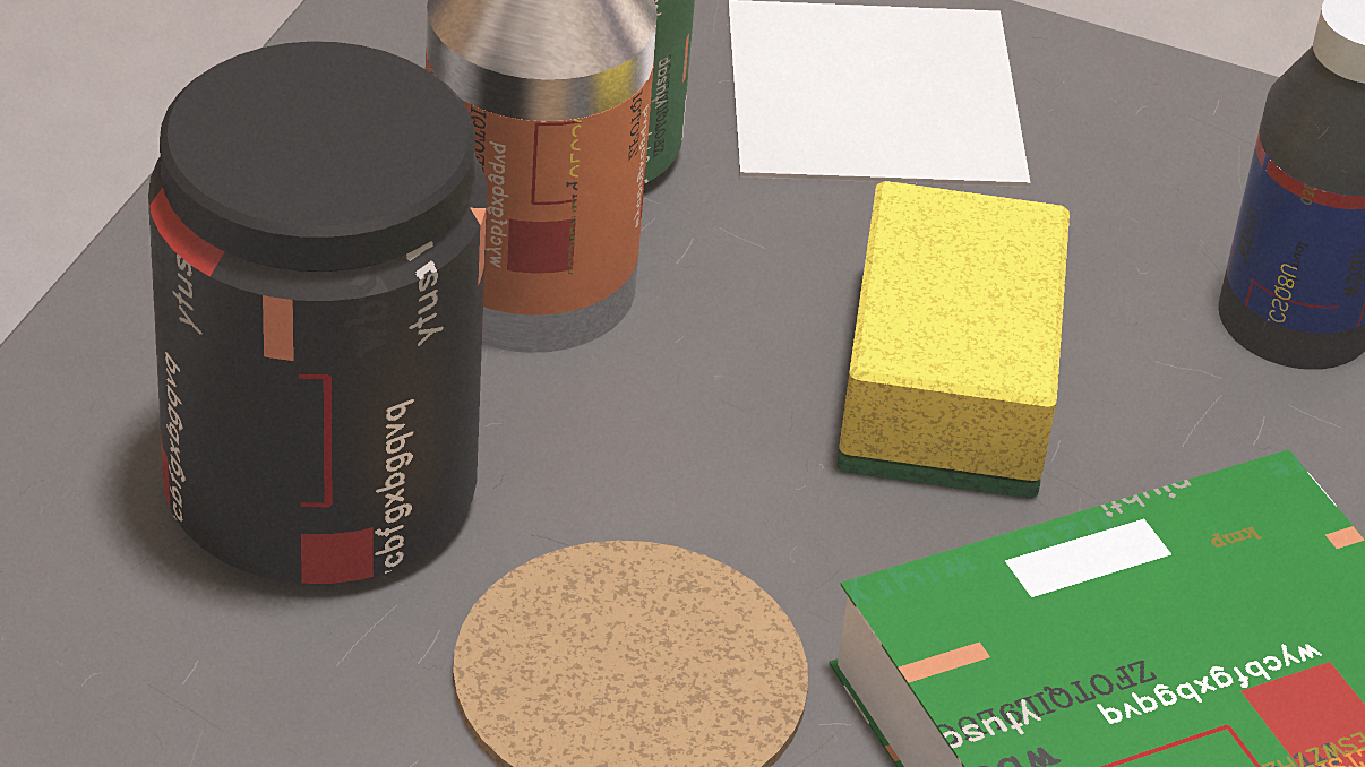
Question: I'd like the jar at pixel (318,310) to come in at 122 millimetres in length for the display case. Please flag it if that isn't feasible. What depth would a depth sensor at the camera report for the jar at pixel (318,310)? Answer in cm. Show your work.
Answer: Physical size ≈ 14.7 cm
Opposite edges: (317, 42), (317, 583)
Apparent size = 583 − 42 = 541 px
Focal length ≈ 3220 px
Distance from the camera = focal length × physical size ÷ apparent size = 3220 × 14.7 ÷ 541 = 87.5 cm
